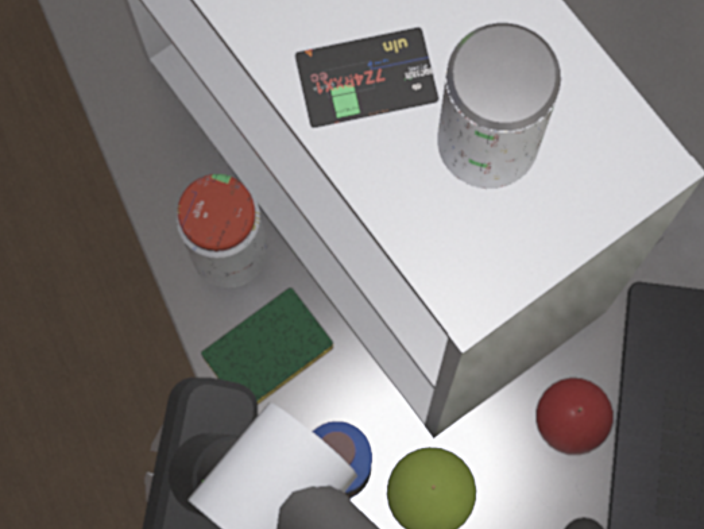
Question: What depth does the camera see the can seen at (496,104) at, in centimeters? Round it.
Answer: 88 cm from the camera.

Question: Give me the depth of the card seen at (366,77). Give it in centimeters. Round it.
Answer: The depth is 102 cm.

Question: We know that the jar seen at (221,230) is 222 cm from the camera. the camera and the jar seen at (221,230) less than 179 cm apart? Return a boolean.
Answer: false

